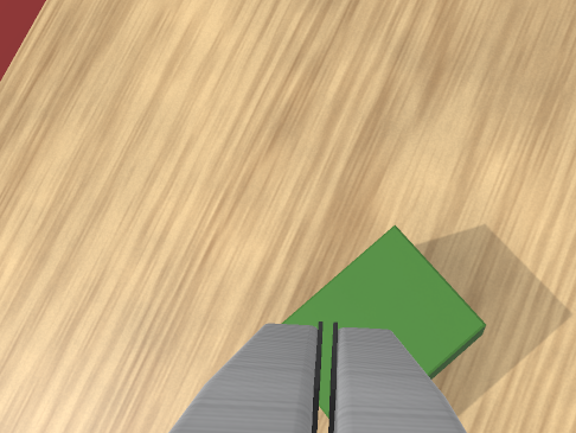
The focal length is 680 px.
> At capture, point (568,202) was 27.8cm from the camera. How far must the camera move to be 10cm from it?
17.8cm
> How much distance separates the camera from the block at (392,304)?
roughly 24.2cm
